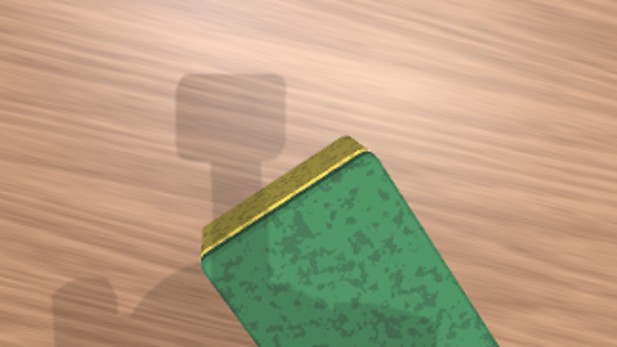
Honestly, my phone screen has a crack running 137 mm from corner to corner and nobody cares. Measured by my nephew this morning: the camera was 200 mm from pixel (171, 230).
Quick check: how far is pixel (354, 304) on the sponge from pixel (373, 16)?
Straight line: 85 mm.

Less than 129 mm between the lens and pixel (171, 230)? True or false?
False

